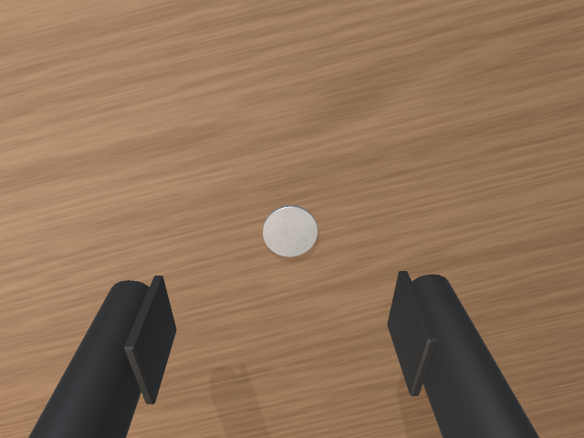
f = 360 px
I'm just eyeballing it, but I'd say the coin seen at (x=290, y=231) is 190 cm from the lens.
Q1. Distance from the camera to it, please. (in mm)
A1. 128 millimeters

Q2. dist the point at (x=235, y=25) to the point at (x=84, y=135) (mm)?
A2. 58 millimeters

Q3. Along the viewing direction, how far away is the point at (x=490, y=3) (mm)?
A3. 106 millimeters

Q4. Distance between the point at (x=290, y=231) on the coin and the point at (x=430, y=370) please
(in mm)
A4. 64 millimeters

